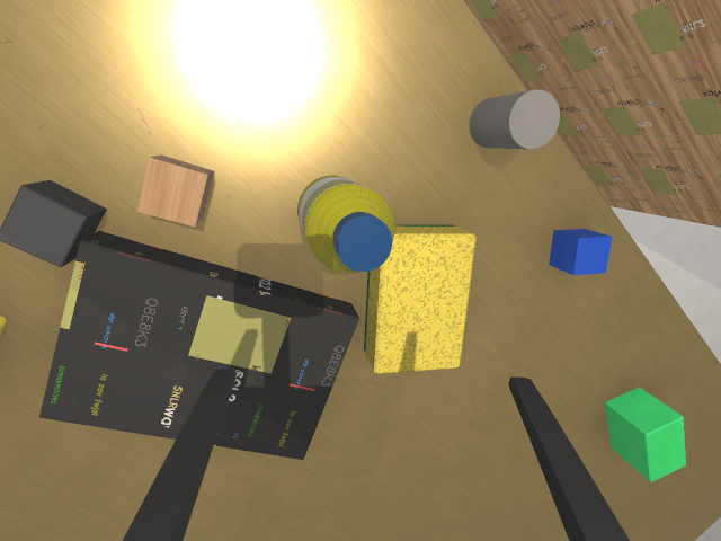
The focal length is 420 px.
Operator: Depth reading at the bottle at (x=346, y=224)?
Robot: 8.4in
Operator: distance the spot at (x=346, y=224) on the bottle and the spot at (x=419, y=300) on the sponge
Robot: 5in
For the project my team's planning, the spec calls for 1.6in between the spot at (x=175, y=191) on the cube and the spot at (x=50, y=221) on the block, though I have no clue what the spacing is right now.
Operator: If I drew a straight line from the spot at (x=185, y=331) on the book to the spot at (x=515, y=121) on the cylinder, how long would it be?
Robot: 10.5in
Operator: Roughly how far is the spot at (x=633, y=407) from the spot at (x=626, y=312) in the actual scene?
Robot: 3.9in
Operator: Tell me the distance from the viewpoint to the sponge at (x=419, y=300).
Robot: 12.5in
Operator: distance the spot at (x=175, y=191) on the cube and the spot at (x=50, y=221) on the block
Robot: 2.9in
